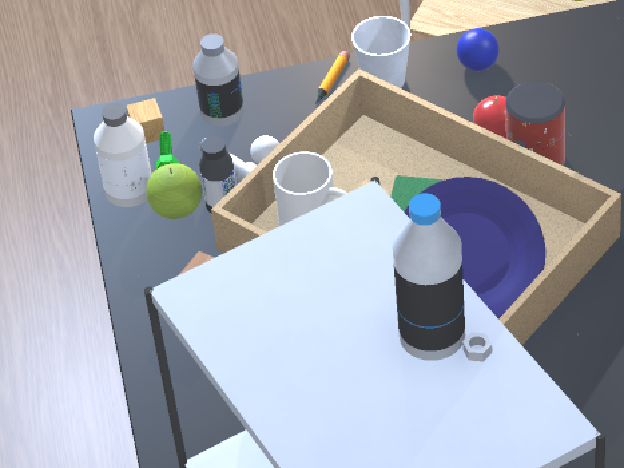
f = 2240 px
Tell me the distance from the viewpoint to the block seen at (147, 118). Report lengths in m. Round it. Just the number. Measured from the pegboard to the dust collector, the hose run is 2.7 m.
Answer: 2.9
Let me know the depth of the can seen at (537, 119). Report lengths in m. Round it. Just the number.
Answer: 2.8
